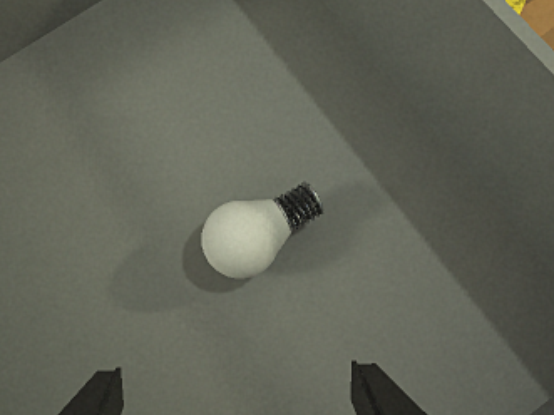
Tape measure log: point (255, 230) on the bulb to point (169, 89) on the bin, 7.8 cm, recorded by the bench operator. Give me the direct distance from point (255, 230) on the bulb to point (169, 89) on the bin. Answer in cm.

7.8 centimeters

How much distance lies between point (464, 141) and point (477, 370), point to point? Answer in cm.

8.4 centimeters

